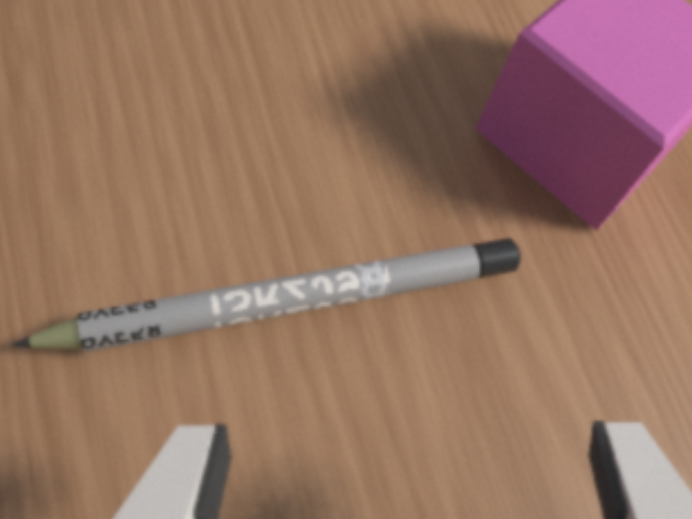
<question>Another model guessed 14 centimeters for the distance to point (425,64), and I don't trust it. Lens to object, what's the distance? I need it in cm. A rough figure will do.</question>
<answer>Approximately 22 centimeters.</answer>
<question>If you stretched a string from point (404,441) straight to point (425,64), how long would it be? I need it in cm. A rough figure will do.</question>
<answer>The distance is about 10 centimeters.</answer>
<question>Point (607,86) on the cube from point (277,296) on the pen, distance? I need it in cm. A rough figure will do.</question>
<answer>The distance is about 8 centimeters.</answer>
